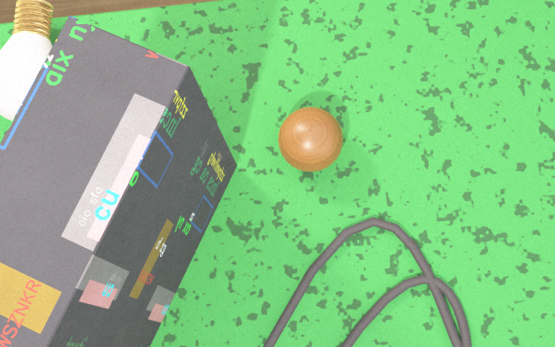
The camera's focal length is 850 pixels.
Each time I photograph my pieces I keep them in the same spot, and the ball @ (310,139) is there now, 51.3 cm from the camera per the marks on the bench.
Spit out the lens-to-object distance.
51.3 cm
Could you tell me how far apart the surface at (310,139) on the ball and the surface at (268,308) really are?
11 cm
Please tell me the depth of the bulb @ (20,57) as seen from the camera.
52.8 cm
